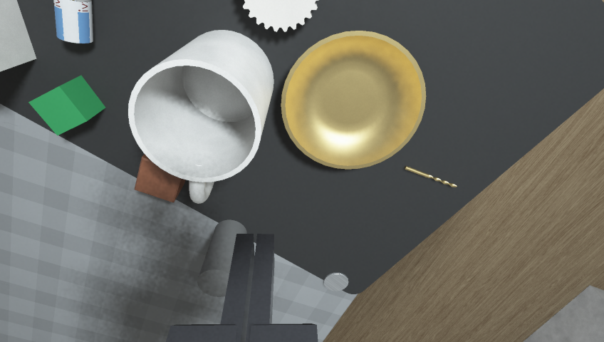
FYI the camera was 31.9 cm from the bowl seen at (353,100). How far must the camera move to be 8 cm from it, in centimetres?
23.9 cm
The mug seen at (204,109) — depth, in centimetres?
32.5 cm
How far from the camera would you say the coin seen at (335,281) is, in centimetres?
43.5 cm
